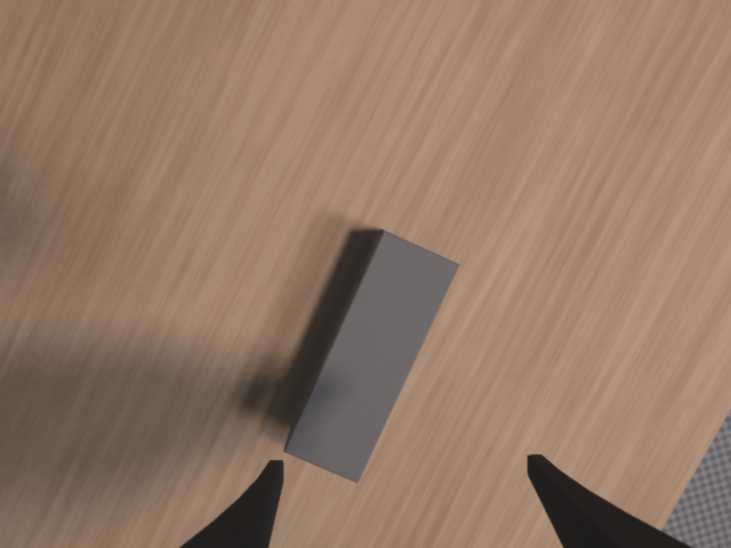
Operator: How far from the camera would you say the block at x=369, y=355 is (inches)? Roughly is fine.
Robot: 12 inches.
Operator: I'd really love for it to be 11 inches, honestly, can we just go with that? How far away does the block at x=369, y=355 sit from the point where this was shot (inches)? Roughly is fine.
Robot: That's 12 inches.
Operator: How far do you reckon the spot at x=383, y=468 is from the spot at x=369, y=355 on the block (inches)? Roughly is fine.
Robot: About 4 inches.
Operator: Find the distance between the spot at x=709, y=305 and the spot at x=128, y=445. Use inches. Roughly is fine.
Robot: Approximately 14 inches.
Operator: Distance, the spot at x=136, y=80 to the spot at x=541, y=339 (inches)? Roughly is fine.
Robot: The distance is about 11 inches.
